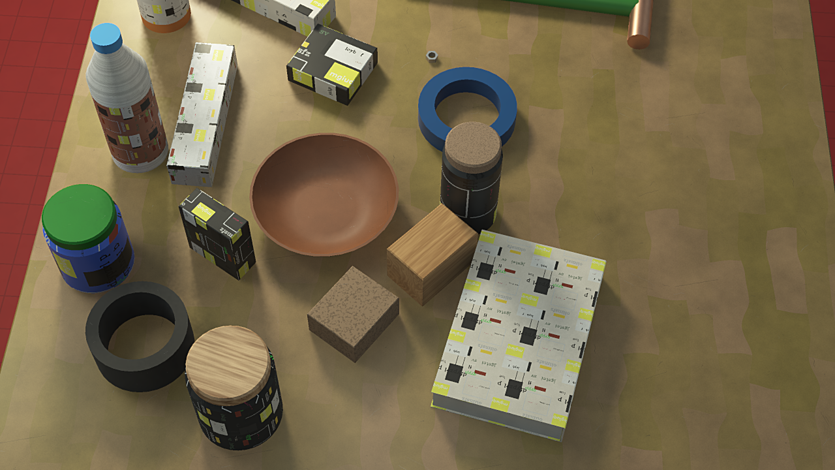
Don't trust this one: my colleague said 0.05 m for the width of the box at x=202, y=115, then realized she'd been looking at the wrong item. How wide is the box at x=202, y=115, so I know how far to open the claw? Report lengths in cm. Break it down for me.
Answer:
Distance from the camera ≈ 141.8 cm
Edges: (180, 109), (226, 119)
Apparent size = √((226 - 180)² + (119 - 109)²) = 47 px
Focal length ≈ 1260 px
Real size = distance from the camera × apparent size / focal length = 141.8 × 47 / 1260 = 5.3 cm
